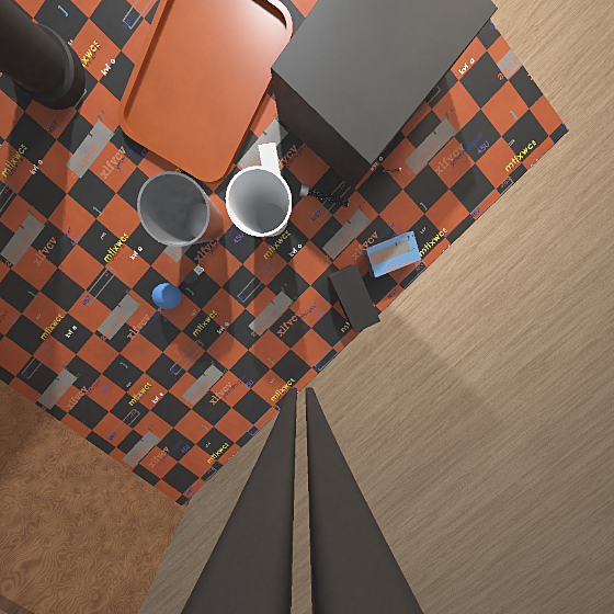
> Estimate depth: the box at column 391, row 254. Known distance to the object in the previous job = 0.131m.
0.369m
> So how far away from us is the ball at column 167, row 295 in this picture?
0.36m
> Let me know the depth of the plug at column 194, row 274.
0.382m
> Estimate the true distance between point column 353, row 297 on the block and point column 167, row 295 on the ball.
0.28m
